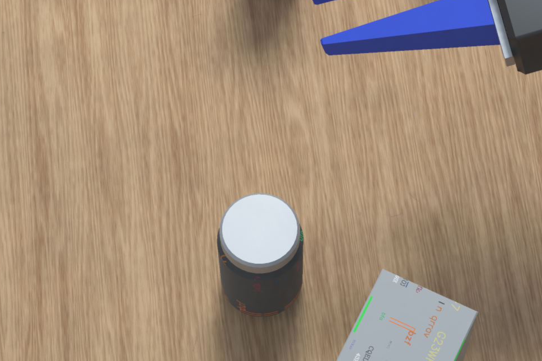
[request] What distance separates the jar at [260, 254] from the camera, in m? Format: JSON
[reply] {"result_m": 1.111}
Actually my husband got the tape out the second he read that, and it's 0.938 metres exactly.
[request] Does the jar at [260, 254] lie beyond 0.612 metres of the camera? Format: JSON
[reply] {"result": true}
